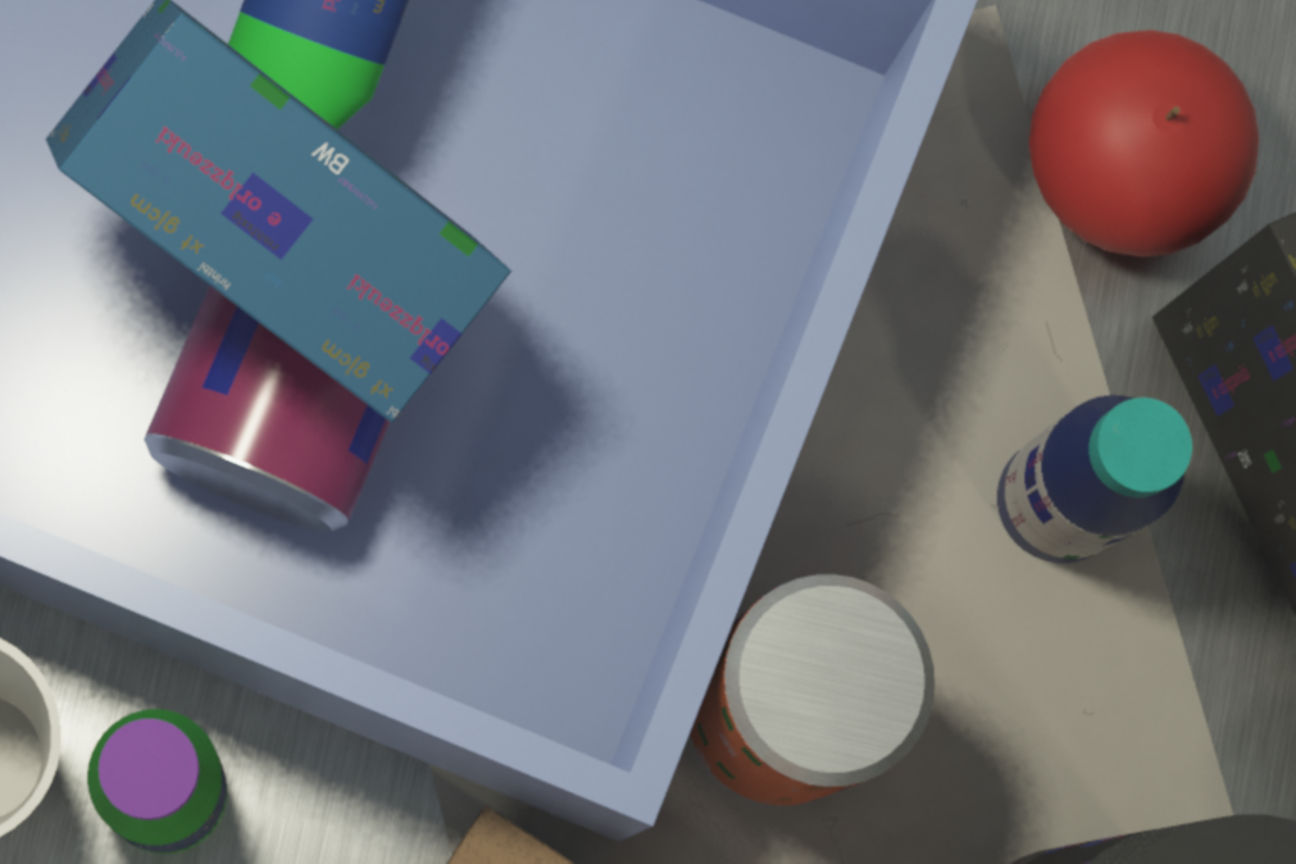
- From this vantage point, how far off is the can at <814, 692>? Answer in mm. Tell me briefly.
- Somewhere near 1074 millimetres.
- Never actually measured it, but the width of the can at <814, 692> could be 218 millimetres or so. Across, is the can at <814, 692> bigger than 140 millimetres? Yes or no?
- No.
